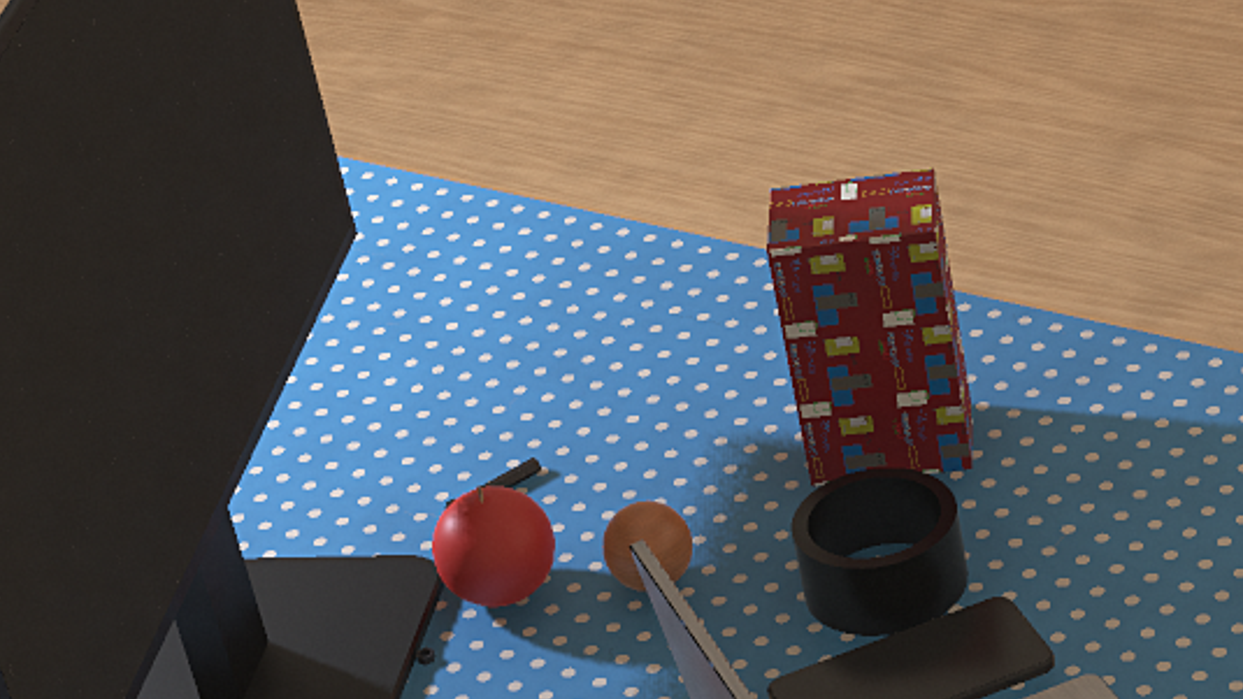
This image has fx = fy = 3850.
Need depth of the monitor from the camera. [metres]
2.03
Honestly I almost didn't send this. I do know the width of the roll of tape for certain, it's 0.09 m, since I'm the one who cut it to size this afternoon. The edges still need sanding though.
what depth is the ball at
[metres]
2.19
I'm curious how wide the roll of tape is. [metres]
0.09
